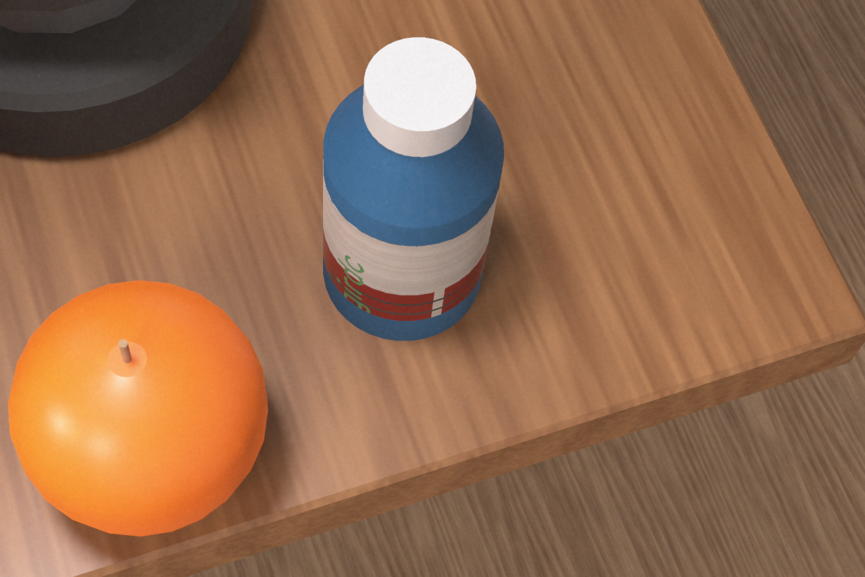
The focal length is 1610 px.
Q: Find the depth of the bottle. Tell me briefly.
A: Its depth is about 44.3 centimetres.
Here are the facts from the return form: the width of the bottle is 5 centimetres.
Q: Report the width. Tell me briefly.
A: 5 centimetres, going by the figure you gave.
